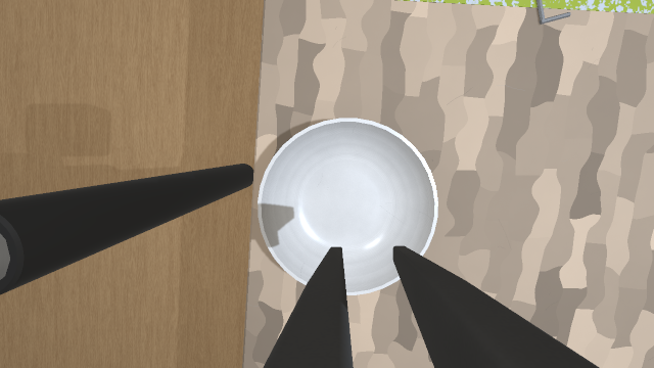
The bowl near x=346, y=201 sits 29cm from the camera.
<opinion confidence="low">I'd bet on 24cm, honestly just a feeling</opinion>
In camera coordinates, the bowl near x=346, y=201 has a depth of 29cm.
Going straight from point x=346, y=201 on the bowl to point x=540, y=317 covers 22cm.
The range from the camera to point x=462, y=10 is 27cm.
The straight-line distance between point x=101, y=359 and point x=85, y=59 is 115cm.
